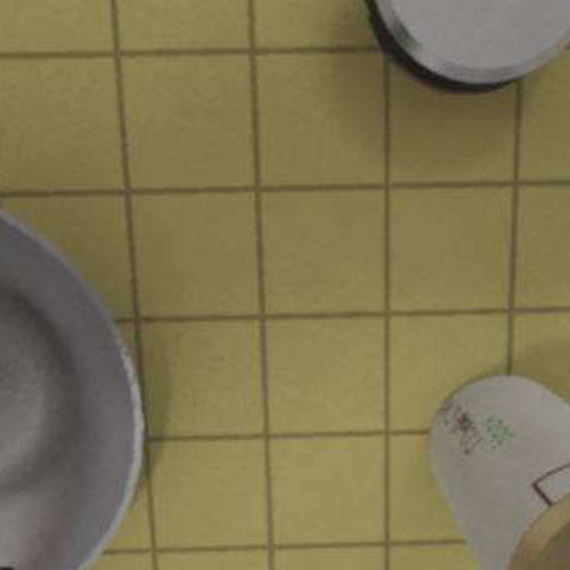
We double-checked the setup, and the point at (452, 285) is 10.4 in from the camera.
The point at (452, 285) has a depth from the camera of 10.4 in.
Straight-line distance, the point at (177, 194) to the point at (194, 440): 4 in.
